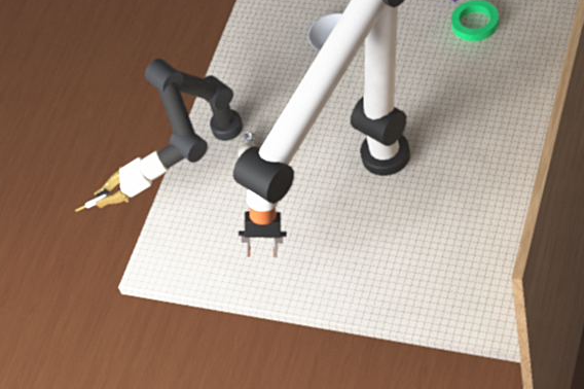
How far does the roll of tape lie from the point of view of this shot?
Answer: 3.59 m
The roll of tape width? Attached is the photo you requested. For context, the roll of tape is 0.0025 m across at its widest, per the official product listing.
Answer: Roughly 0.11 m. The 0.0025 m figure must have the wrong number or unit.
